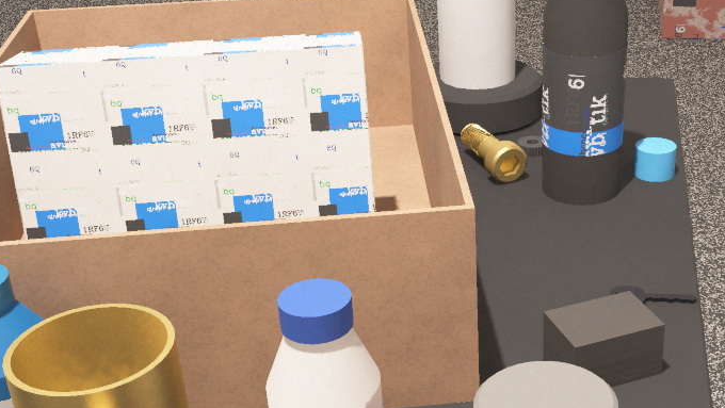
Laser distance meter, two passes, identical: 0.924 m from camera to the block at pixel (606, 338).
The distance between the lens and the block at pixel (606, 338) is 0.924 m.
